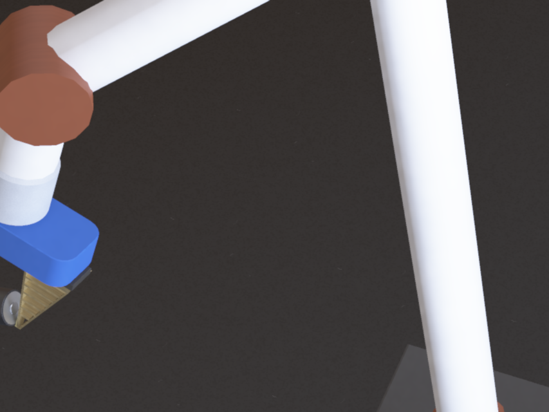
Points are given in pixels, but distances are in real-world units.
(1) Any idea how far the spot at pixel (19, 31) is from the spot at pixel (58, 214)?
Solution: About 0.15 m.
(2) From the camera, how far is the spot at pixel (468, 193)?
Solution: The spot at pixel (468, 193) sits about 1.42 m away.
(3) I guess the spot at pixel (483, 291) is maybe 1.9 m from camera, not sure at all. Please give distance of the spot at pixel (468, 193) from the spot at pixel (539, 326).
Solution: roughly 1.55 m
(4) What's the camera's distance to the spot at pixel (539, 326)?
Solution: The spot at pixel (539, 326) sits about 2.93 m away.
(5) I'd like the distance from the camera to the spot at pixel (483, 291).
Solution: Depth: 2.98 m.
